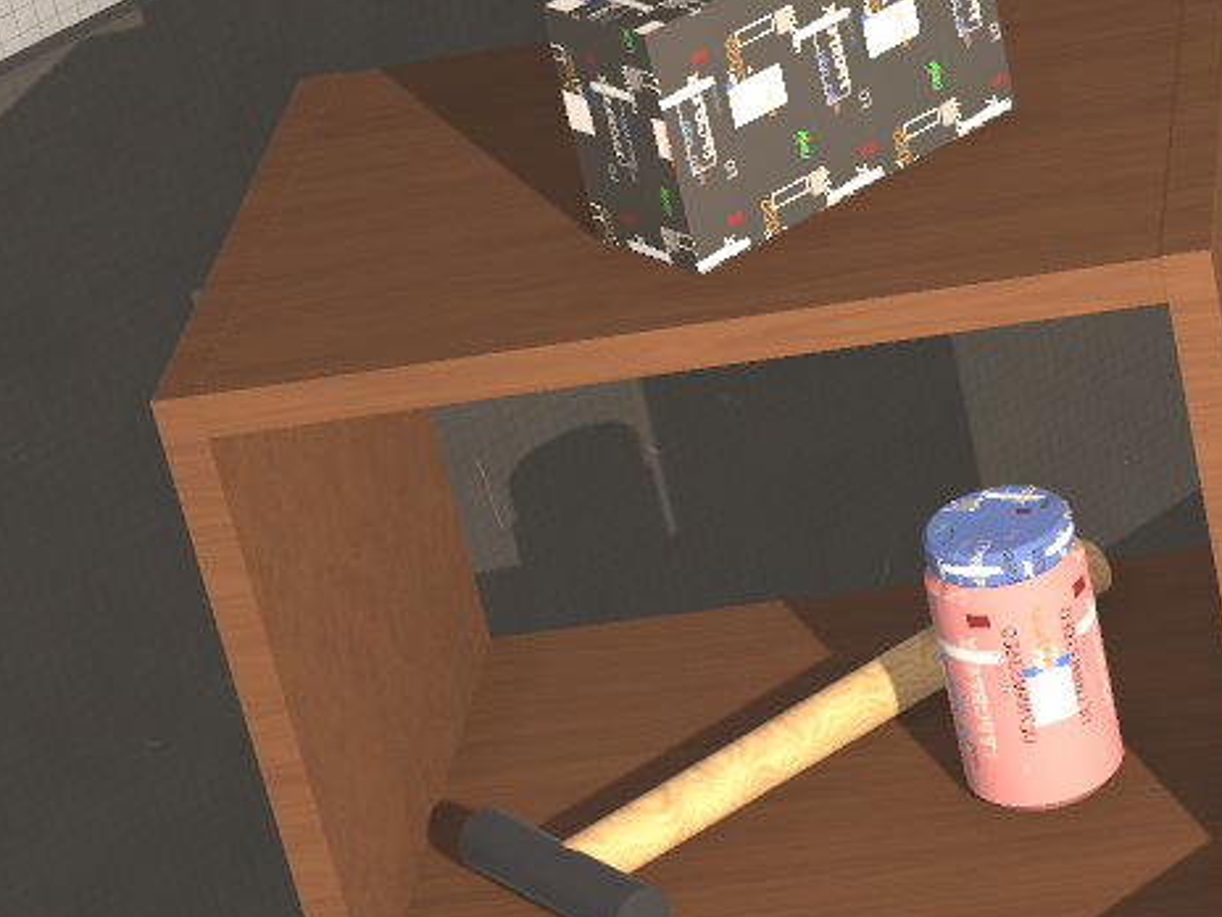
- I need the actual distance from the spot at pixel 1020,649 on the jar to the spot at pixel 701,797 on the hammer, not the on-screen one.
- Roughly 16 centimetres.
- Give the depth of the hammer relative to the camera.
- Roughly 200 centimetres.
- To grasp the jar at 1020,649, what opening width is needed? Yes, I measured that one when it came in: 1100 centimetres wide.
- 1100 centimetres can't be right. It looks like about 6 centimetres.
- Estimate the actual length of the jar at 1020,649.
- Roughly 13 centimetres.
